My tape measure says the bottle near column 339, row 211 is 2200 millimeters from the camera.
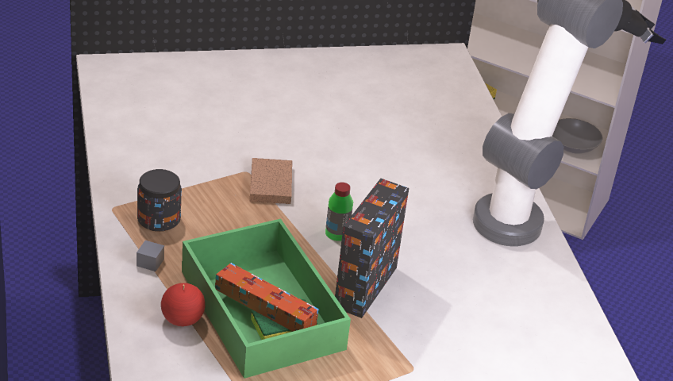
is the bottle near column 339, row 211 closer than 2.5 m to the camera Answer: Yep
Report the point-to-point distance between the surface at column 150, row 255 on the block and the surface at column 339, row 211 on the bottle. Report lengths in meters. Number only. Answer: 0.31
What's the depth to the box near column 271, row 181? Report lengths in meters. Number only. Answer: 2.32
